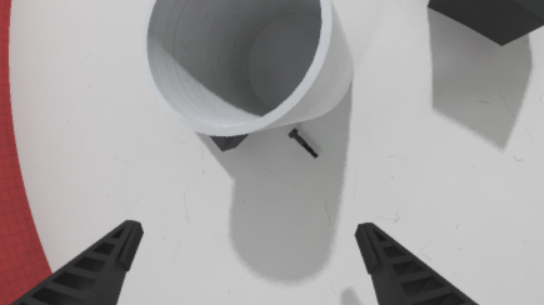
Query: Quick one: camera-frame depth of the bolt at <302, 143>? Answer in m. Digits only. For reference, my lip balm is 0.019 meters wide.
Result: 0.178
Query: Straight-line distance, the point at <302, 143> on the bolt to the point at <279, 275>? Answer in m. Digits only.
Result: 0.108
